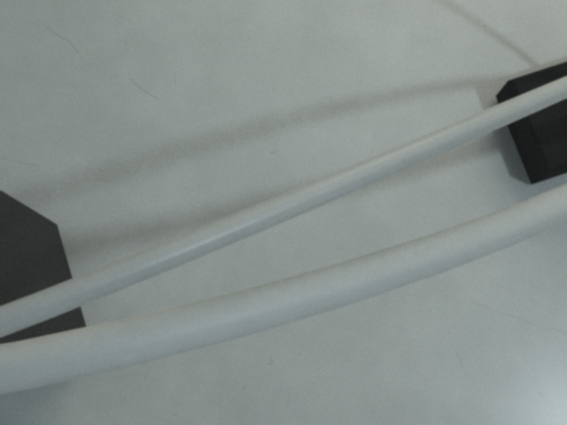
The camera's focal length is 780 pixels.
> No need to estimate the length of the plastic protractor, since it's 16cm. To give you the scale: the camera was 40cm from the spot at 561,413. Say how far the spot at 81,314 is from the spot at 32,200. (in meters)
0.069 m
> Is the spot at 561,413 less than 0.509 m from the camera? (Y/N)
Y
